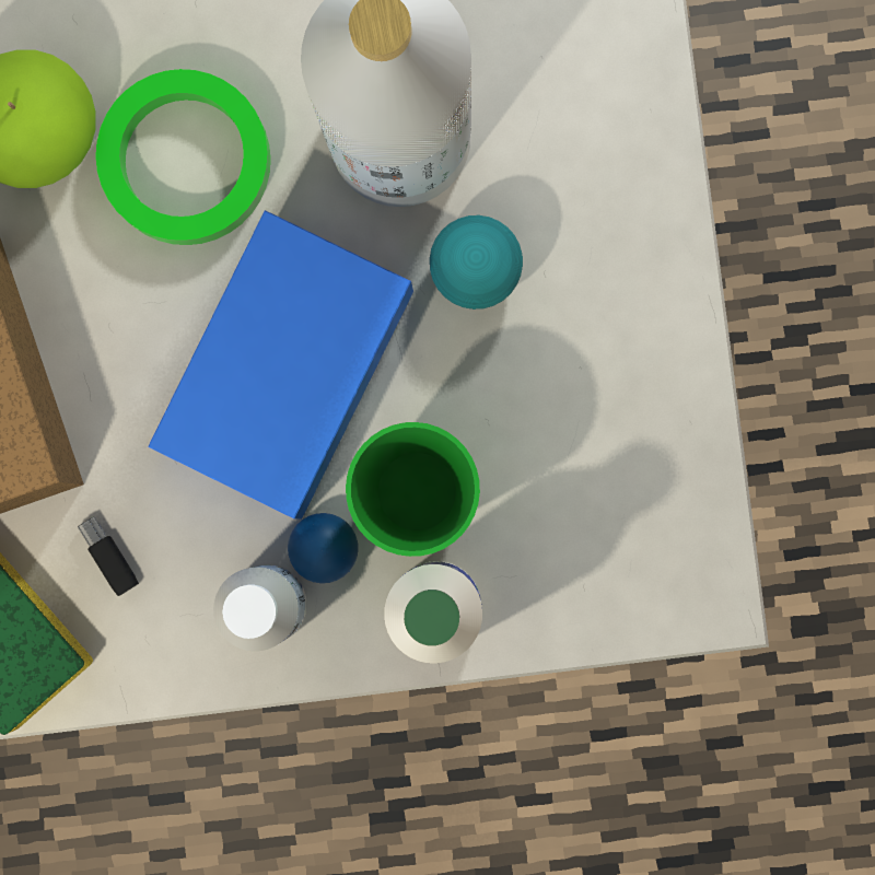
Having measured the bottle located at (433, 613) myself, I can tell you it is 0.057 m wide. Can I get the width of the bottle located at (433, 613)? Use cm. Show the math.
Actual span: about 5.7 cm (your figure)
There's nothing to calculate: the width is 5.7 cm.
